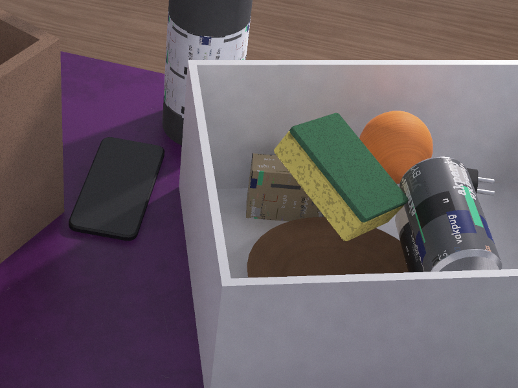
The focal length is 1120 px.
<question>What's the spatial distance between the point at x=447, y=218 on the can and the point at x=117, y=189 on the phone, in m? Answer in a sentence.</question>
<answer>They're about 0.384 meters apart.</answer>
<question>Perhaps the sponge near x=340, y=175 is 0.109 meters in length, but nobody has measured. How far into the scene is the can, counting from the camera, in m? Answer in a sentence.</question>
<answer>It's 0.979 meters away.</answer>
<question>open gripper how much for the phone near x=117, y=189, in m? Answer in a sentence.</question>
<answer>It's about 0.074 meters across.</answer>
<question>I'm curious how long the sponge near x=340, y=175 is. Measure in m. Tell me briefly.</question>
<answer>Around 0.117 meters long.</answer>
